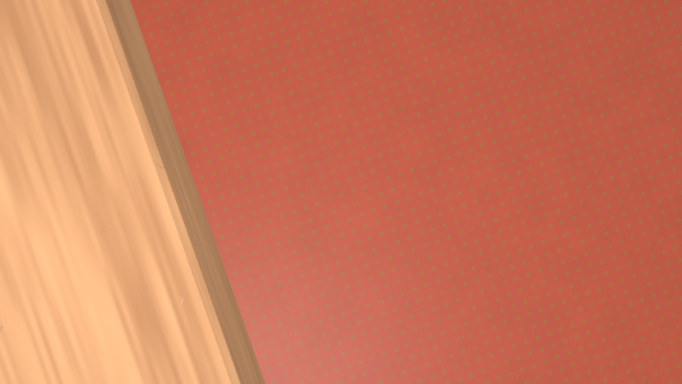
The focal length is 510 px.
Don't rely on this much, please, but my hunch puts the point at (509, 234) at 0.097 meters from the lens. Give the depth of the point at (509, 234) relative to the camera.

0.834 meters

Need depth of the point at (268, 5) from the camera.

0.832 meters

